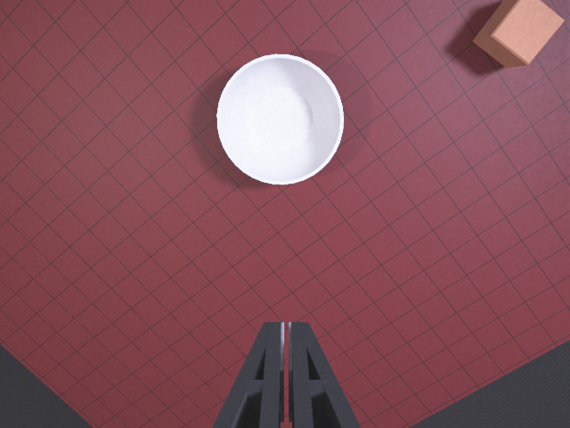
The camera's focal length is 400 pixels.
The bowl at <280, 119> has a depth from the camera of 39 centimeters.
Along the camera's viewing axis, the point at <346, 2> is 35.9 centimeters out.
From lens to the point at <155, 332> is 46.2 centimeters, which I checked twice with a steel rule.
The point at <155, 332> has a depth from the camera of 46.2 centimeters.
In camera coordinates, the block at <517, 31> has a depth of 31.3 centimeters.
